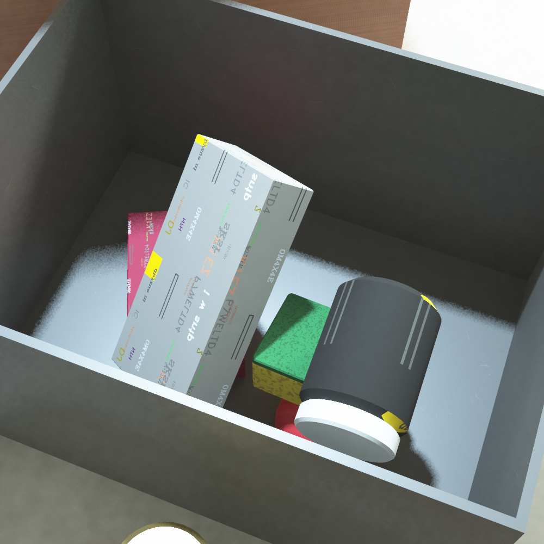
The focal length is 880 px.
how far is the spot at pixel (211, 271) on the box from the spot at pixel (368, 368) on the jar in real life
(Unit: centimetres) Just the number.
12.8
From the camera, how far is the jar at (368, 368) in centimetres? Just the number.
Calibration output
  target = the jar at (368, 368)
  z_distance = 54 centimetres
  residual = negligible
54
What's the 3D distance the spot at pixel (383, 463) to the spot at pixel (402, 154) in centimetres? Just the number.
24.6
